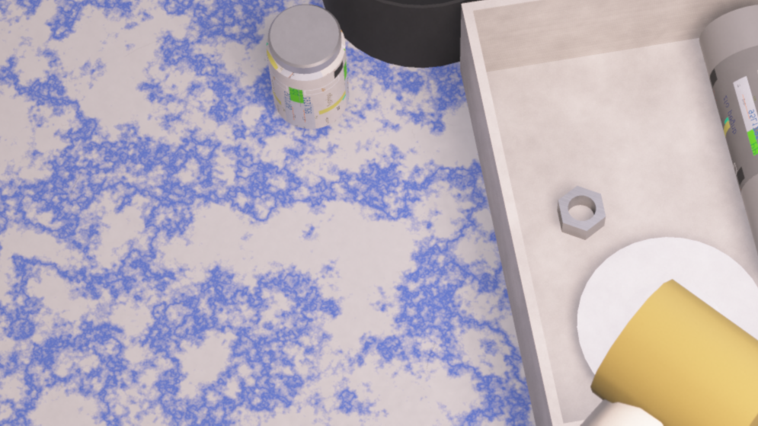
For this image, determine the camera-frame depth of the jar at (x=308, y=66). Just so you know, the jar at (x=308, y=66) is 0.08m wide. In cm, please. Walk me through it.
True size: about 8.0 cm (as stated)
Edges: (269, 69), (346, 63)
Size in pixels = sqrt((346 - 269)^2 + (69 - 63)^2) = 77 px
Focal length: about 2080 px
Depth = focal length * true size / size in pixels = 2080 * 8.0 / 77 = 216.1 cm
